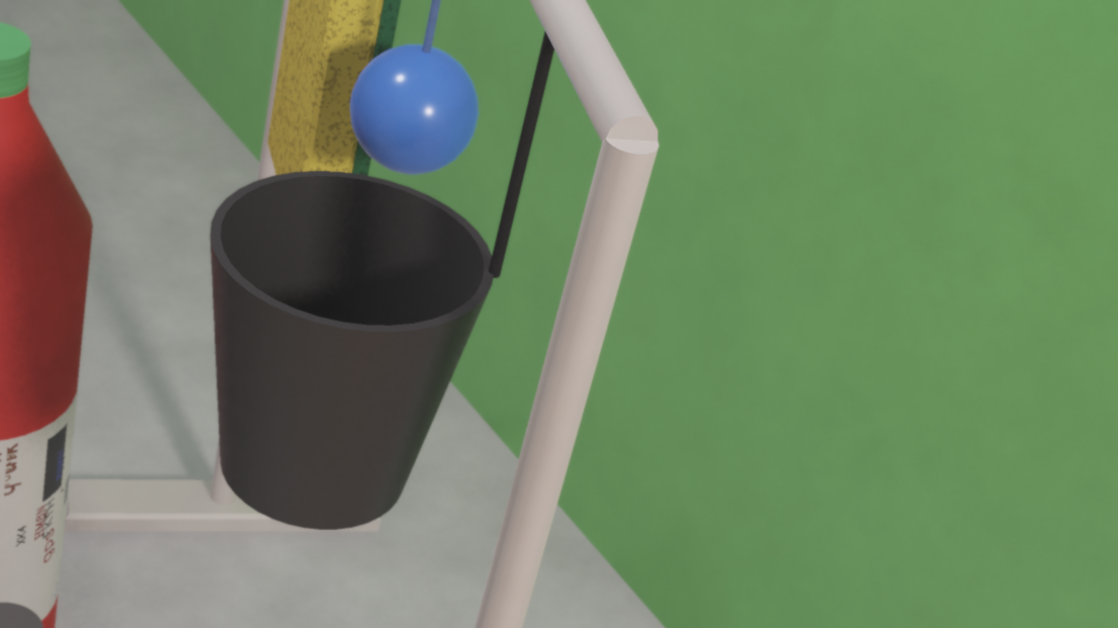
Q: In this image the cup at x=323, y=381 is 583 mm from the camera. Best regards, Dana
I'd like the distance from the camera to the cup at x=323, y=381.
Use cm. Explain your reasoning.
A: Depth = 58.3 cm, as given
There's nothing to calculate: the depth is 58.3 cm.
